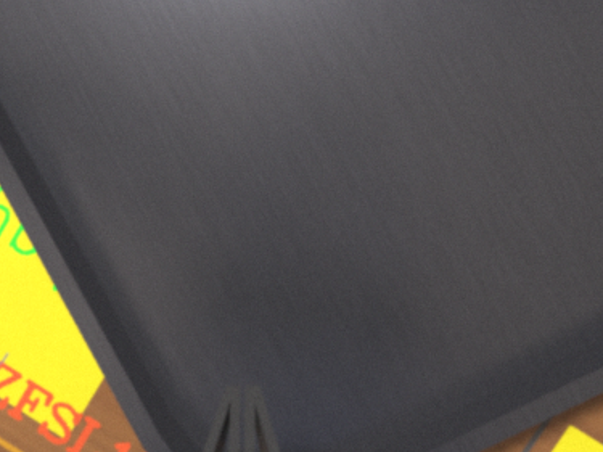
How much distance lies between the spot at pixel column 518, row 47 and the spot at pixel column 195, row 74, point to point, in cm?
8.8 cm
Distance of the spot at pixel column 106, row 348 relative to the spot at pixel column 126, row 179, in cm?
4.7 cm
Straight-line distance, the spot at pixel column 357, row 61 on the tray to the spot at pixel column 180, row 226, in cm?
6.7 cm
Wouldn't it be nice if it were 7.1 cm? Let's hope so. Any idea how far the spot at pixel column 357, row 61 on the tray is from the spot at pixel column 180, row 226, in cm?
6.7 cm
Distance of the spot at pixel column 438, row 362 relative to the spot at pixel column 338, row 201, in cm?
5.3 cm
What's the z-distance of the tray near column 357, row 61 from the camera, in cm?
20.2 cm
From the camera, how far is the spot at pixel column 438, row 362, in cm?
21.3 cm
